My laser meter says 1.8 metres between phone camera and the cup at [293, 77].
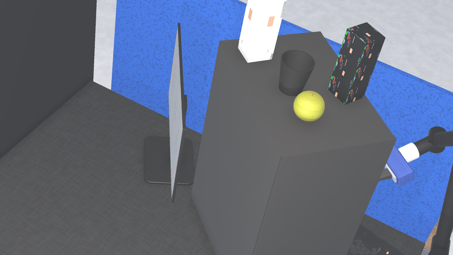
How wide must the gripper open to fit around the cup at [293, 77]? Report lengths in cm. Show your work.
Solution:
Depth = 180.0 cm (given)
Edges: (280, 65), (307, 79)
Span in the image = sqrt((307 - 280)**2 + (79 - 65)**2) = 30 px
Focal length ~ 740 px
Actual span = depth * span in the image / focal length = 180.0 * 30 / 740 = 7.3 cm
